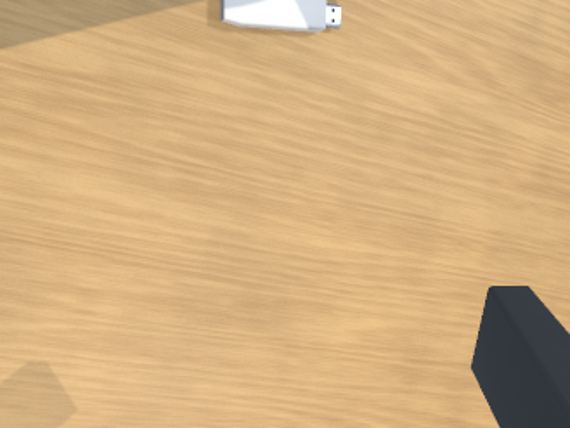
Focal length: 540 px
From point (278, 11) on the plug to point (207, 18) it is 1 inch.
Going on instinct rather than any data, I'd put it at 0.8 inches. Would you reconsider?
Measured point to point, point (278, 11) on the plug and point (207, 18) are 1 inch apart.
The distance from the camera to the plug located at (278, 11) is 7.3 inches.
